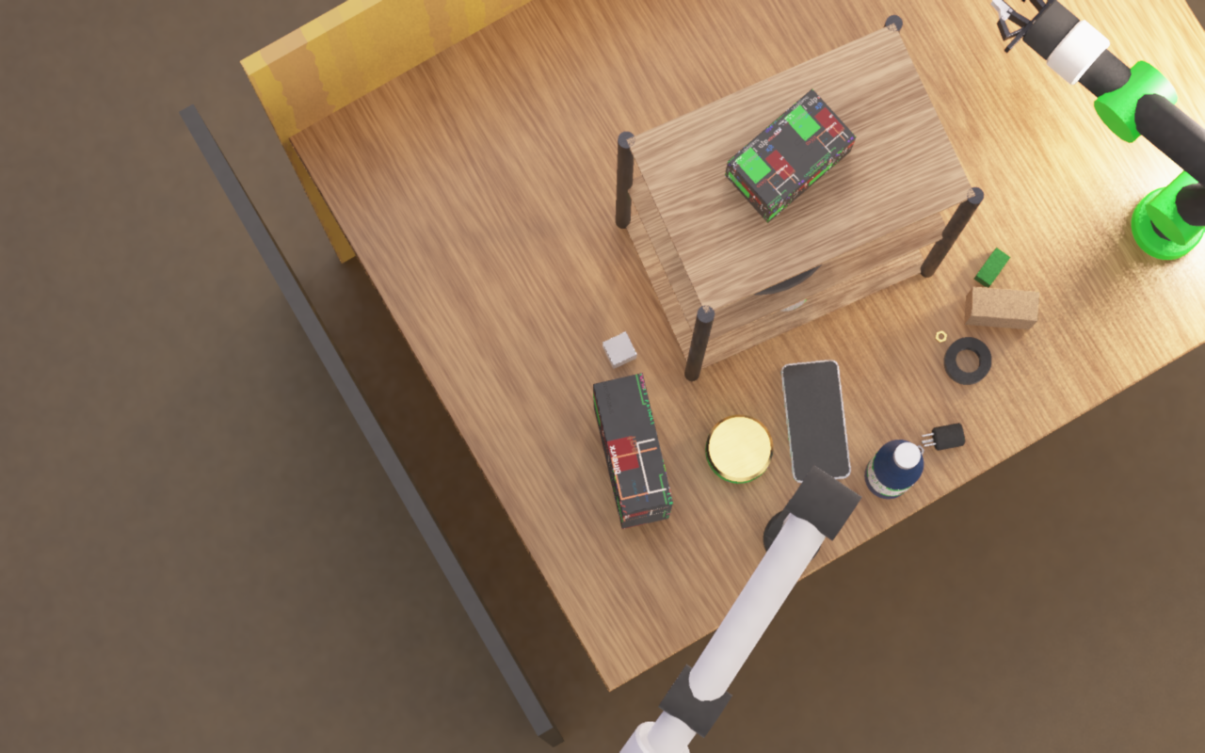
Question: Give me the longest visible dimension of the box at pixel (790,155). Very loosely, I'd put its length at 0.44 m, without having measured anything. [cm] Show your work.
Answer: Depth ≈ 310.8 cm
Edges: (743, 195), (836, 115)
Size in pixels = √((836 - 743)² + (195 - 115)²) = 123 px
Focal length ≈ 2830 px
Real size = depth · size in pixels / focal length = 310.8 · 123 / 2830 = 13.5 cm
